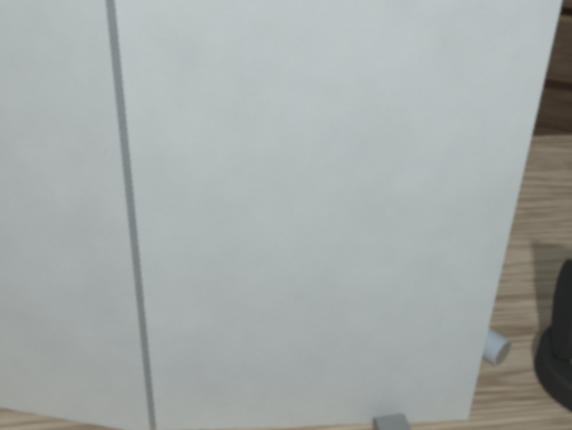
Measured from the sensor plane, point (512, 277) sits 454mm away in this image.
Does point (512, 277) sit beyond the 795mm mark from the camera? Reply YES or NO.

NO.

